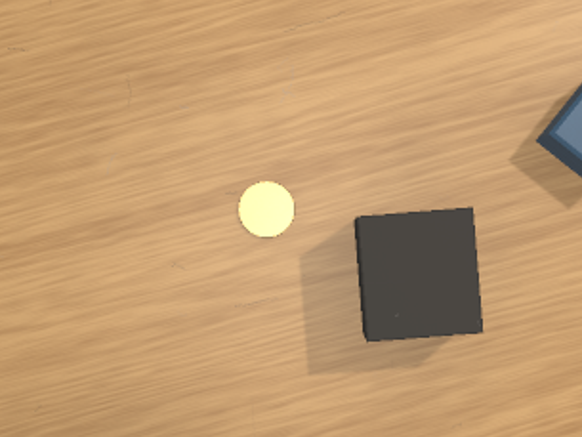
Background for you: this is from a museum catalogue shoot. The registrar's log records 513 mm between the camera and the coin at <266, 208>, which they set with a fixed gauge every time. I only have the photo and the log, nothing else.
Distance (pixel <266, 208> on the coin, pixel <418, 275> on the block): 89 mm
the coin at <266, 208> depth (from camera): 513 mm
